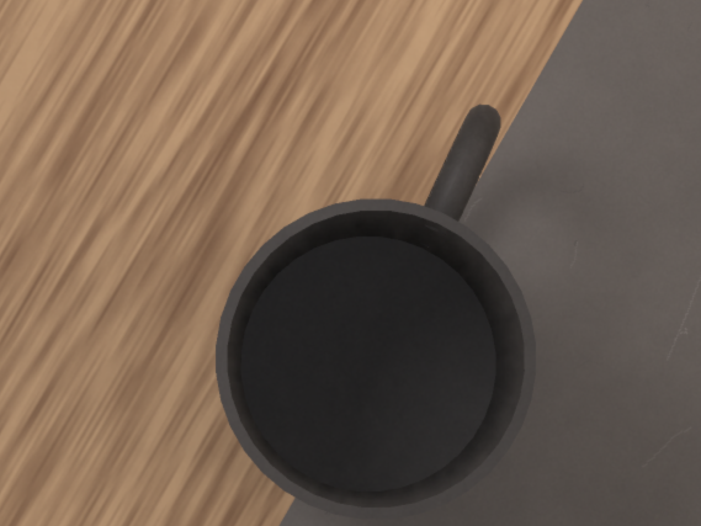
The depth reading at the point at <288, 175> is 72.8 centimetres.
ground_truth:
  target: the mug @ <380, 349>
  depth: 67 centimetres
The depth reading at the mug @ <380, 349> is 67 centimetres.
